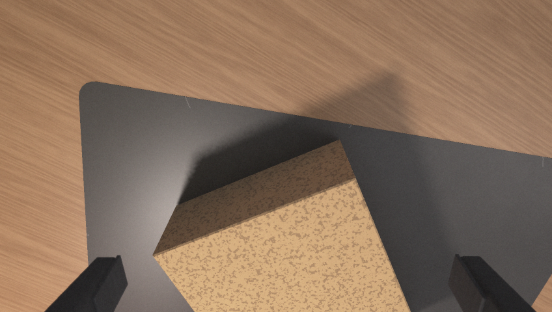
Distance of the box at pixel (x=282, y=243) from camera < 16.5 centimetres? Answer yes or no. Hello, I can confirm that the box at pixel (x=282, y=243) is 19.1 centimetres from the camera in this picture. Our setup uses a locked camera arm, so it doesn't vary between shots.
no
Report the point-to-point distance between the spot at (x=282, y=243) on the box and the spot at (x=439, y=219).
The segment joining the spot at (x=282, y=243) on the box and the spot at (x=439, y=219) has a length of 12.1 centimetres.
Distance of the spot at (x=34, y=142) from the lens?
The spot at (x=34, y=142) is at a depth of 22.4 centimetres.
